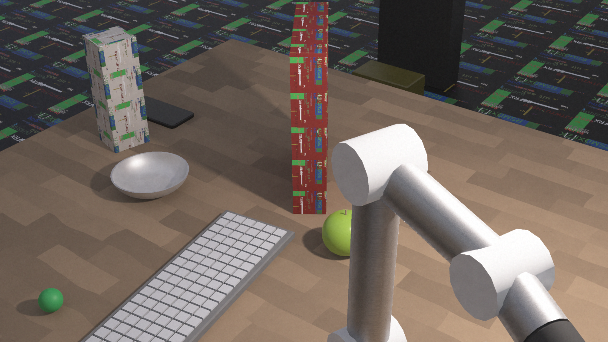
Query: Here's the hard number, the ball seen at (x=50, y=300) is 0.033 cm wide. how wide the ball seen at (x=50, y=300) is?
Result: Roughly 0.033 m. The 0.033 cm figure must have the wrong number or unit.
